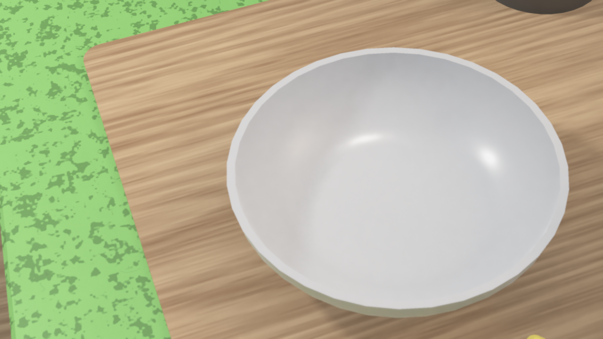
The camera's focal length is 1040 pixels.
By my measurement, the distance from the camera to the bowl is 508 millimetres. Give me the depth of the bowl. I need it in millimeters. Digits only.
508
